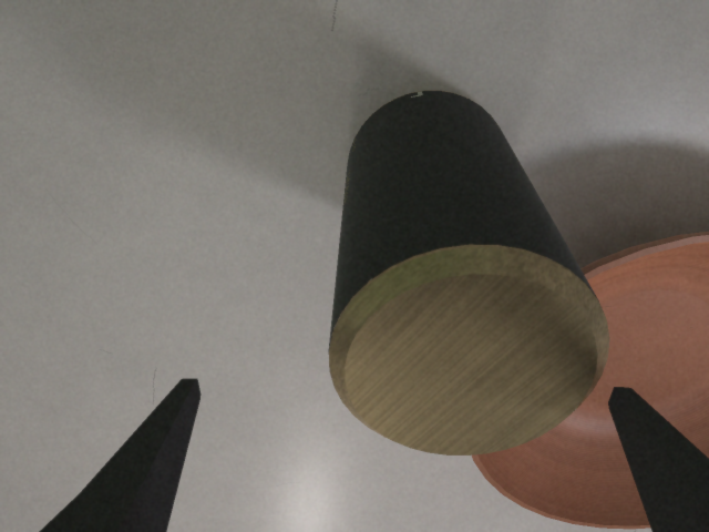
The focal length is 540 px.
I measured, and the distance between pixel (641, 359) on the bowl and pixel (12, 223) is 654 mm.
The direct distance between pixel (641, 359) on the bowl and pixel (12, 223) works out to 654 mm.
